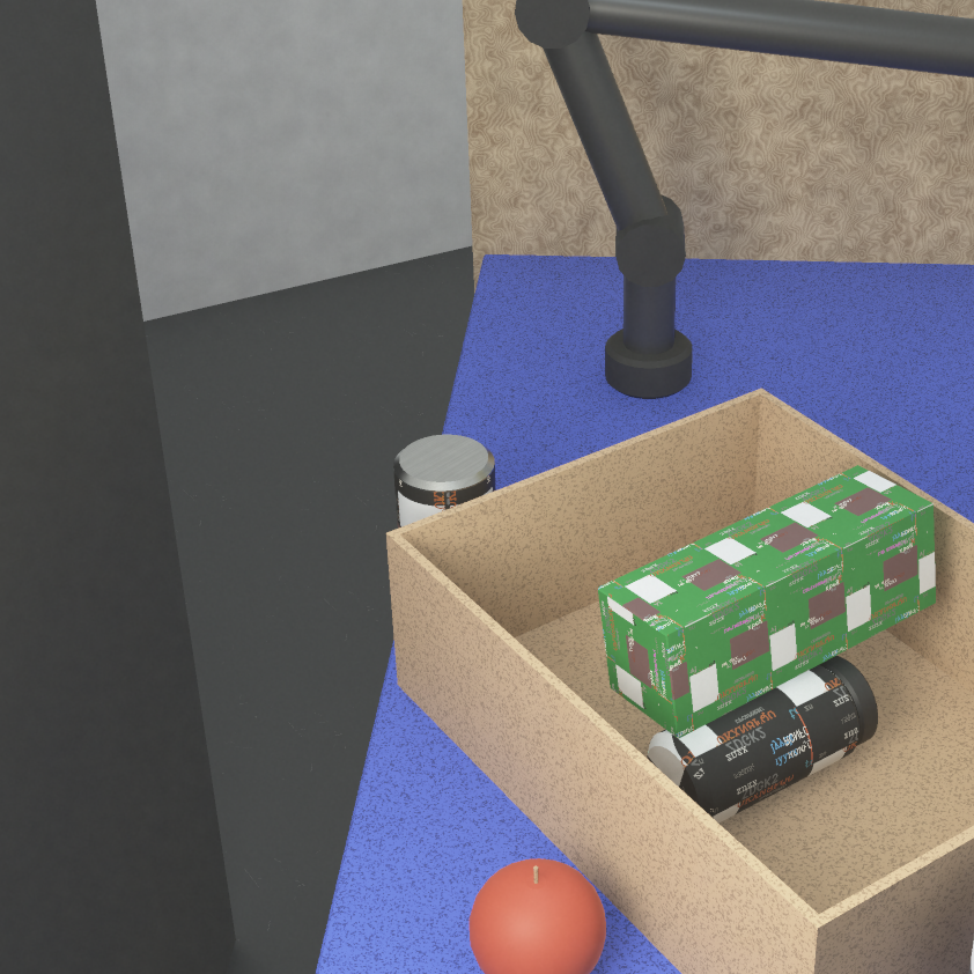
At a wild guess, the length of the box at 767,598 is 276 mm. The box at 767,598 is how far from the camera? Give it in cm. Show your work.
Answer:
Actual span ≈ 21.9 cm
Endpoints: (609, 677), (933, 515)
Apparent span = √((933 - 609)² + (677 - 515)²) = 362 px
Focal length ≈ 1880 px
Depth = focal length · actual span / apparent span = 1880 · 21.9 / 362 = 113.7 cm
